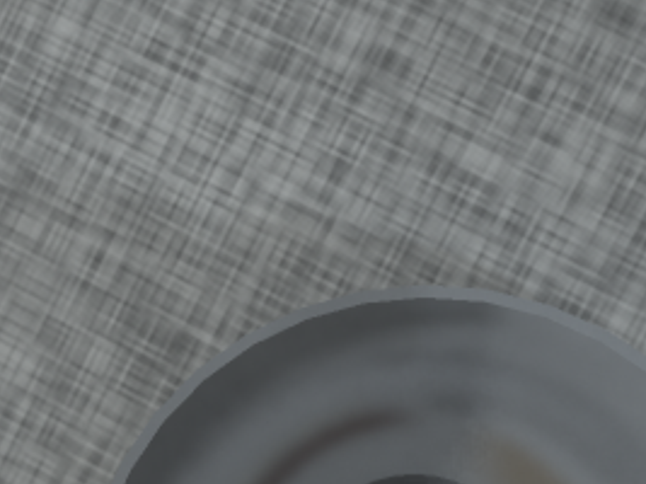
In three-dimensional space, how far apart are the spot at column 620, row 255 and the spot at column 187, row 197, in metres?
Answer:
0.128 m
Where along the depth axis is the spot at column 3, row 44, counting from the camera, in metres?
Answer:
0.305 m
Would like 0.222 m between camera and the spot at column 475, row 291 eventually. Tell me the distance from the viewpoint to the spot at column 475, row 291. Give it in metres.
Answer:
0.236 m
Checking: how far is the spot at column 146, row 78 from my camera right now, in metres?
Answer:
0.302 m
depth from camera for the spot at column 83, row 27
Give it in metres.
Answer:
0.305 m
